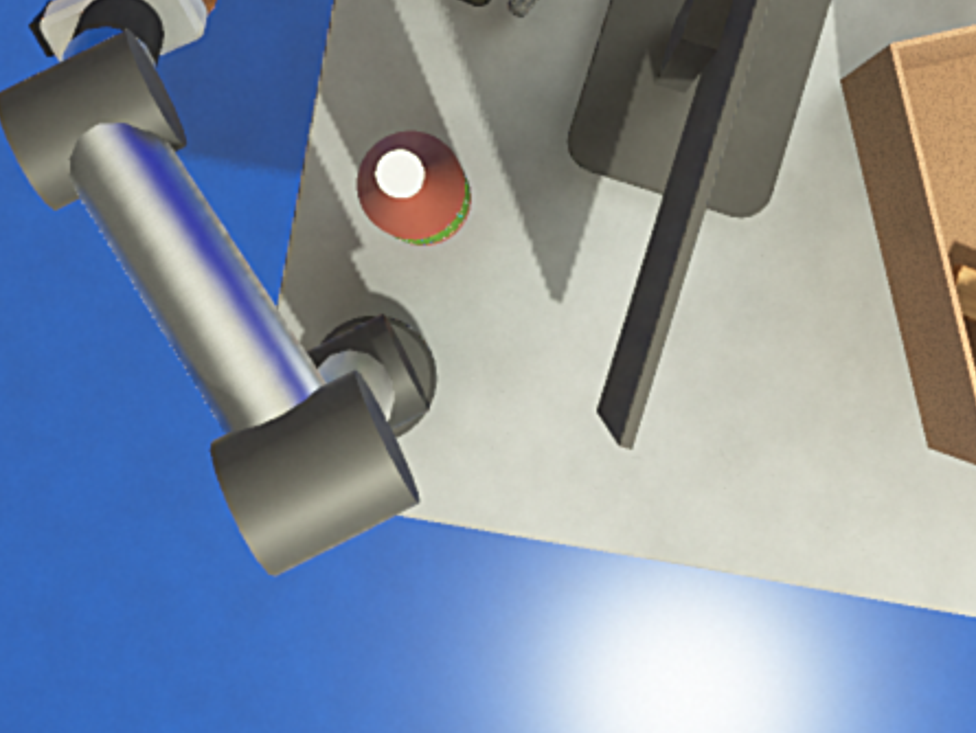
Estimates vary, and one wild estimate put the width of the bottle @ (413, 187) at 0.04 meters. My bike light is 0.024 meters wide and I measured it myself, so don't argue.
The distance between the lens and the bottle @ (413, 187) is 1.27 meters.
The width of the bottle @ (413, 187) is 0.08 meters.
